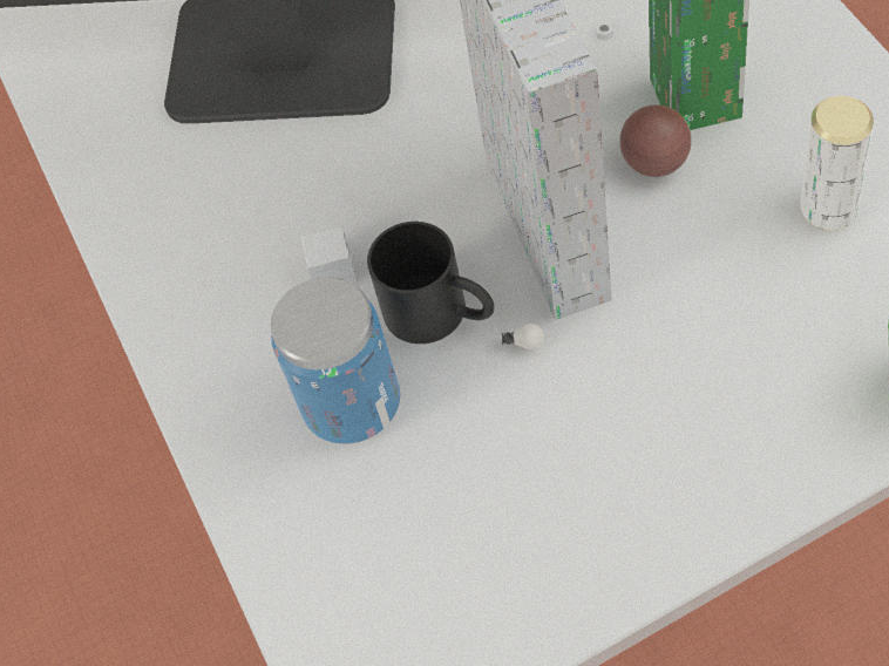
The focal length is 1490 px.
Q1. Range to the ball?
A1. about 4.4 ft

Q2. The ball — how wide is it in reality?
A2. about 0.2 ft

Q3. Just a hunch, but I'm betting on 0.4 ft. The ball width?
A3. about 0.2 ft

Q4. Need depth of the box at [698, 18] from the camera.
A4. about 4.3 ft

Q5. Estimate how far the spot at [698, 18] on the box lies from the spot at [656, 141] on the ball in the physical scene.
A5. about 0.4 ft

